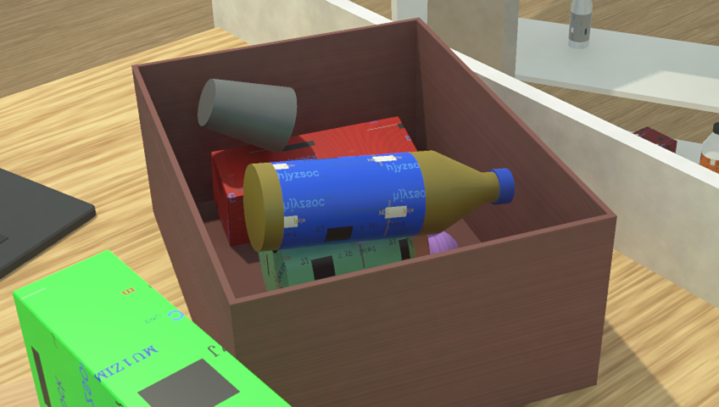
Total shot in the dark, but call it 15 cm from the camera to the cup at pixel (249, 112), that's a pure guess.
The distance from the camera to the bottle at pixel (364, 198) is 87 cm.
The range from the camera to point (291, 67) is 113.6 cm.
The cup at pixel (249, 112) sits 105.7 cm from the camera.
